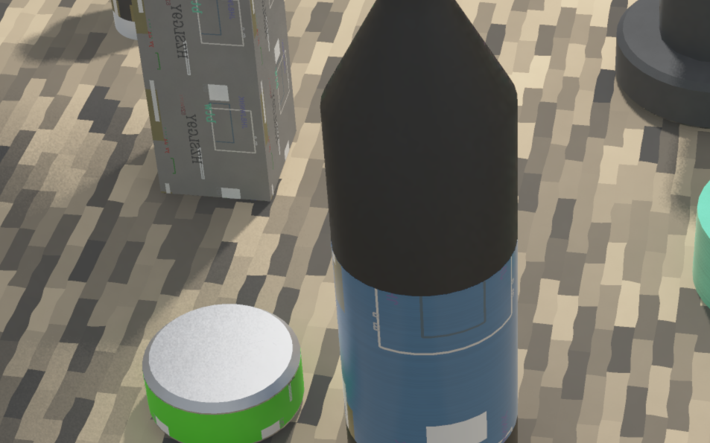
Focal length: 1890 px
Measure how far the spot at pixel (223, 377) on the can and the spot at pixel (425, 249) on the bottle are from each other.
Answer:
20 cm
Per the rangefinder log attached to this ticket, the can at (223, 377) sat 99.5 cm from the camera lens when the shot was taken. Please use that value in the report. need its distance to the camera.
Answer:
99.5 cm
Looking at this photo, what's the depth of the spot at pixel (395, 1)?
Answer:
79.2 cm
